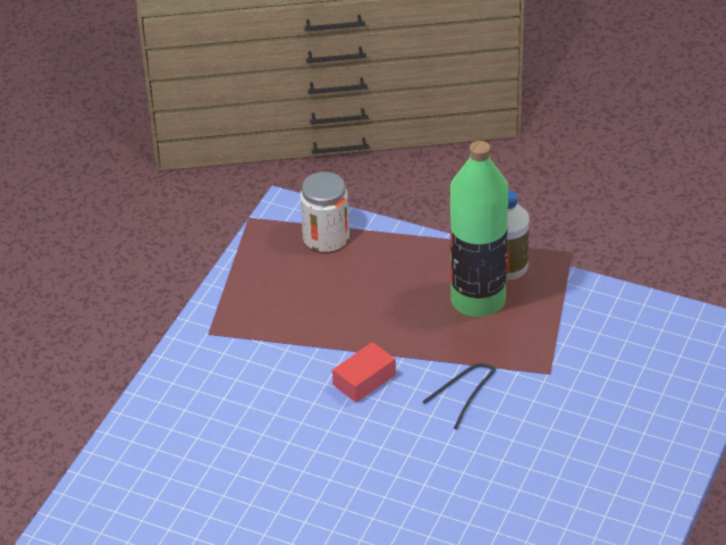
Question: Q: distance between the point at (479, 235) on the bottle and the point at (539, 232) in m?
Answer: about 1.52 metres

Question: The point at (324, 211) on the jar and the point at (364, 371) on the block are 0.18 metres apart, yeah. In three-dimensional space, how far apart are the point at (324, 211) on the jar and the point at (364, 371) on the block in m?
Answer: 0.18 metres

